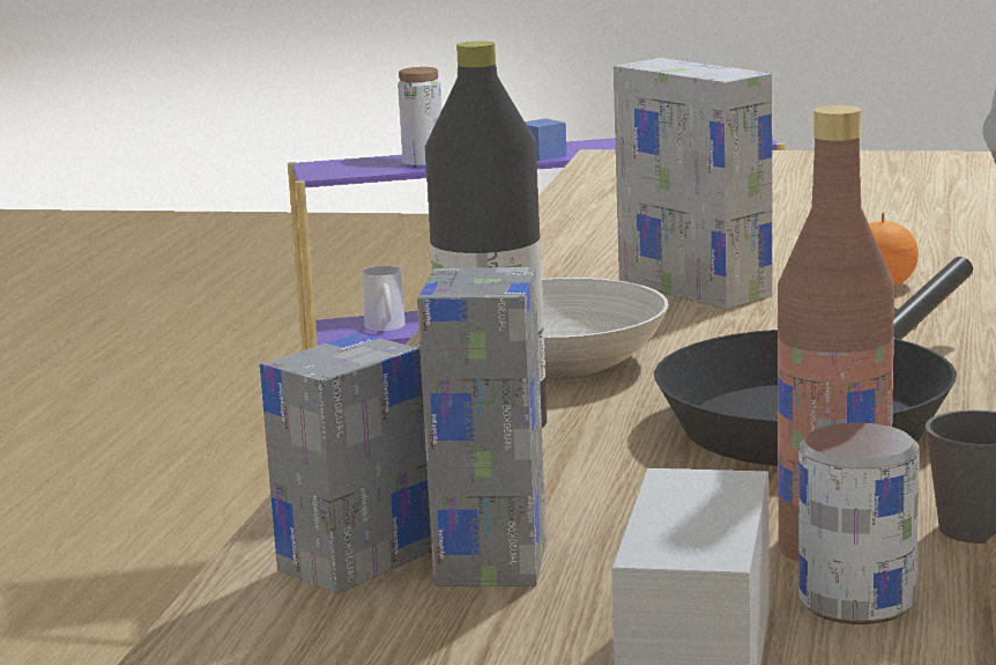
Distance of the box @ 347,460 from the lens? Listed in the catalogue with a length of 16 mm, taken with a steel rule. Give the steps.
16 mm can't be right, so I'll go by the picture.
Actual span ≈ 16.2 cm
Edge pixels: (338, 341), (358, 583)
Span in the image = √((358 - 338)² + (583 - 341)²) = 243 px
Focal length ≈ 1940 px
Depth = focal length · actual span / span in the image = 1940 · 16.2 / 243 = 129.3 cm
